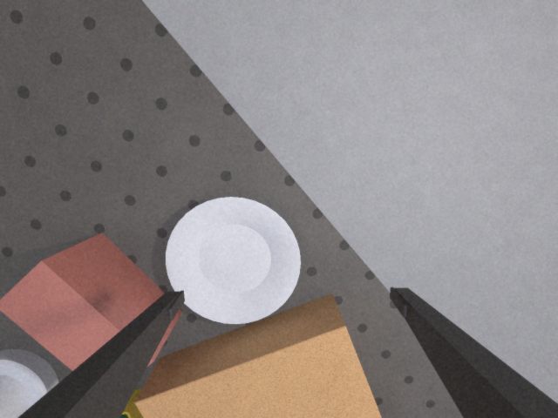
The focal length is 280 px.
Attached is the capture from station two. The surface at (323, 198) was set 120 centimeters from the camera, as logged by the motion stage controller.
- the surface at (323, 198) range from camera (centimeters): 120
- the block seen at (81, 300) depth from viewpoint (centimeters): 27.6
